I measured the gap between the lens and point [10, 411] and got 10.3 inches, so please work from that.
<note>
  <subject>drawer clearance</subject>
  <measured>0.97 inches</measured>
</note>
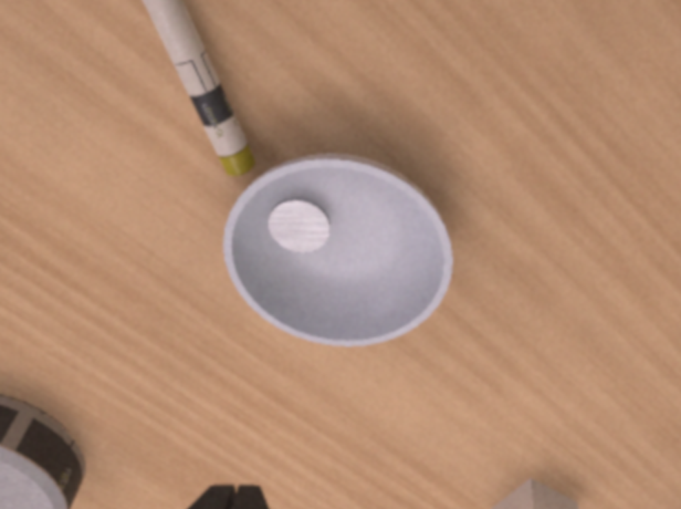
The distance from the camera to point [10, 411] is 10.3 inches.
